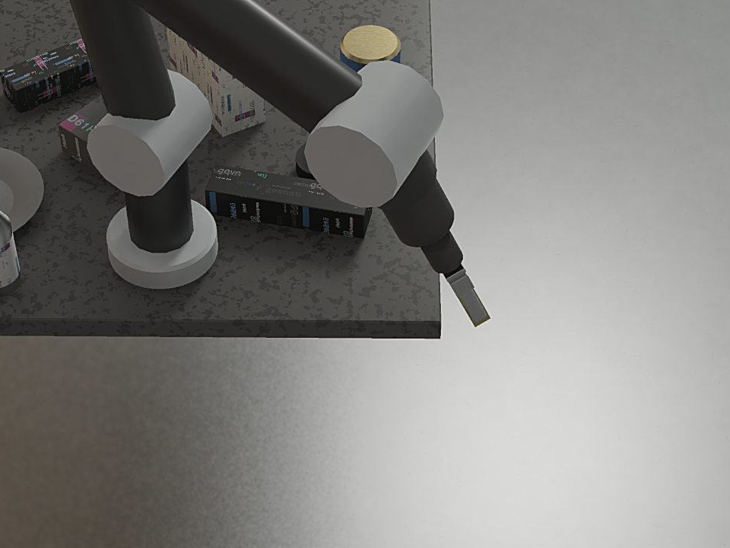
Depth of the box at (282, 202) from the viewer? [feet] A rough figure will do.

7 feet

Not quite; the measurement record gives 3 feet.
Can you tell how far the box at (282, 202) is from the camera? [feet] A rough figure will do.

3 feet

